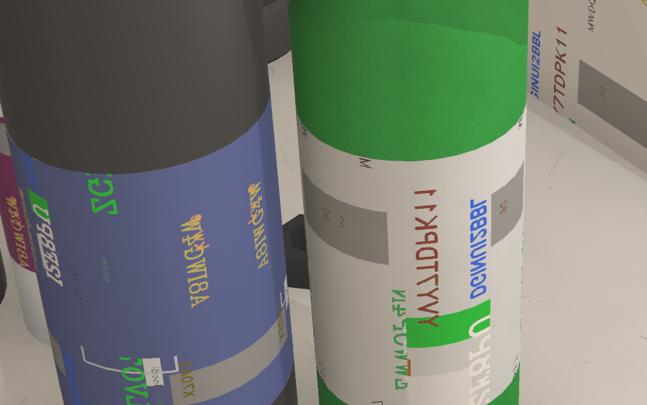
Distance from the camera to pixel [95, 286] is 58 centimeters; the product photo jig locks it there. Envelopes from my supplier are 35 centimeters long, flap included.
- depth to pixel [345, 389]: 63.6 centimeters.
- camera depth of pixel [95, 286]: 58 centimeters.
